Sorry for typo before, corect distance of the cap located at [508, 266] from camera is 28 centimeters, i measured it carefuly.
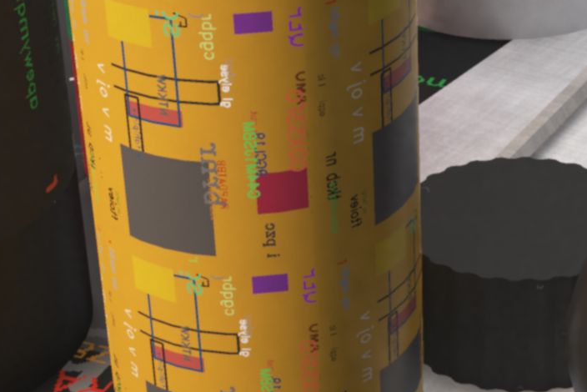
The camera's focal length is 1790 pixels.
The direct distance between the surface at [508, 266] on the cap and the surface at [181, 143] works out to 6.9 centimeters.
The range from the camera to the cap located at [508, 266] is 28 centimeters.
